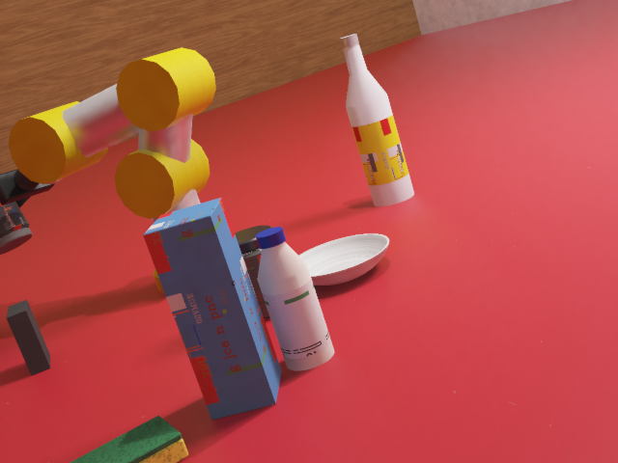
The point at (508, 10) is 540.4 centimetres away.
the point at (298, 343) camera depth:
89.2 centimetres
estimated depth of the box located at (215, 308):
81.3 centimetres
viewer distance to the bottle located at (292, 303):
87.9 centimetres
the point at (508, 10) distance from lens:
540.4 centimetres
